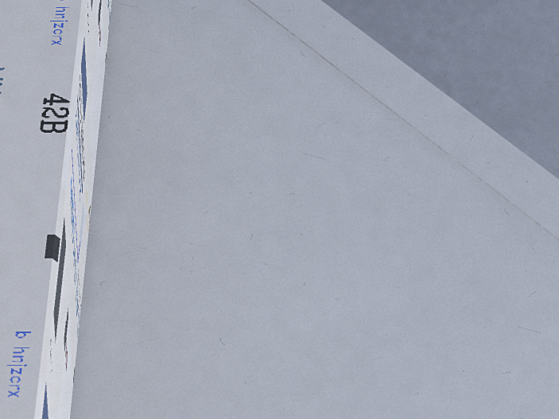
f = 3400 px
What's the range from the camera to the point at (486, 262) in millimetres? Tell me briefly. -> 583 mm, roughly.
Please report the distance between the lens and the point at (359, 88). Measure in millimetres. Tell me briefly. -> Close to 624 mm.
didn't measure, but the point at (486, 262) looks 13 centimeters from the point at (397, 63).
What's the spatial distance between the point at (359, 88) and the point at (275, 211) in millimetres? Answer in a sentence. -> It comes to 40 mm.
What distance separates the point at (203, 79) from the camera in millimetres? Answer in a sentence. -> It's about 627 mm away.
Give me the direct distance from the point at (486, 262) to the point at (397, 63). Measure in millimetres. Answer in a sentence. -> My estimate is 61 mm.
